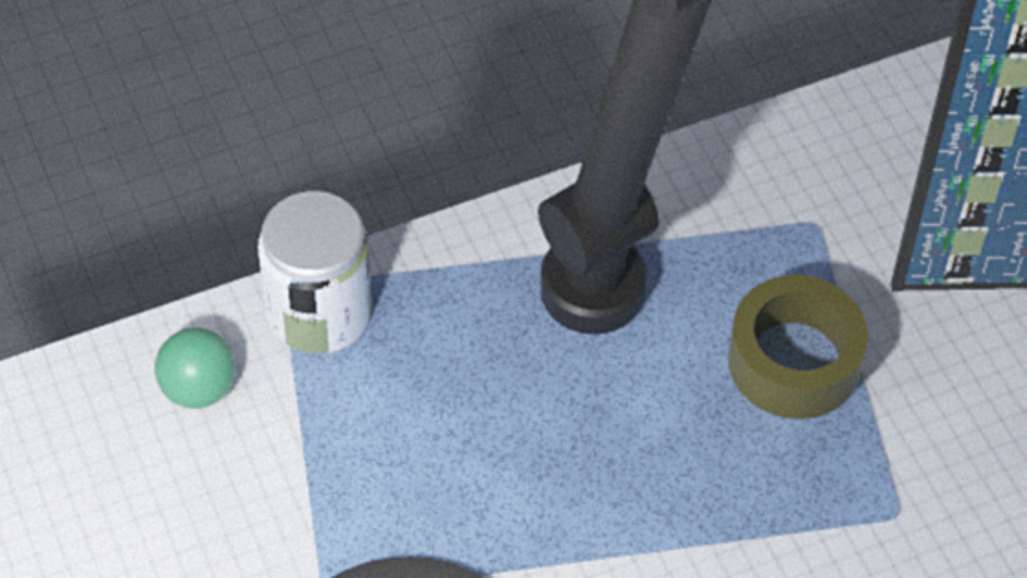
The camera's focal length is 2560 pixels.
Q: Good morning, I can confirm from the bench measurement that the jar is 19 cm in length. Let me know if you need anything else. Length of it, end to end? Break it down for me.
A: True size = 19.0 cm (your figure)
There's nothing to calculate: the length is 19.0 cm.
